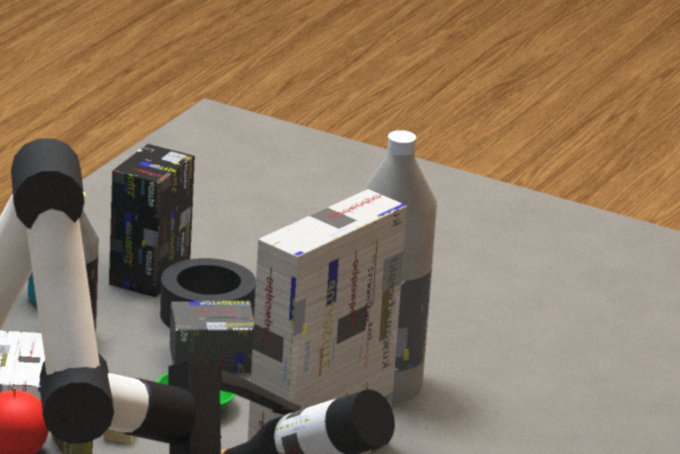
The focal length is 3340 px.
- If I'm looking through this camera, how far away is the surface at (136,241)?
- around 3.94 meters
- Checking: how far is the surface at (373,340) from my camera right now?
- around 3.59 meters
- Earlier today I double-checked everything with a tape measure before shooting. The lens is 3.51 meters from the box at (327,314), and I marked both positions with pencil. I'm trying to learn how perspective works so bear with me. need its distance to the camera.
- 3.51 meters
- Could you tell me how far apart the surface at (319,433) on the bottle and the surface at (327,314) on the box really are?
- around 0.17 meters
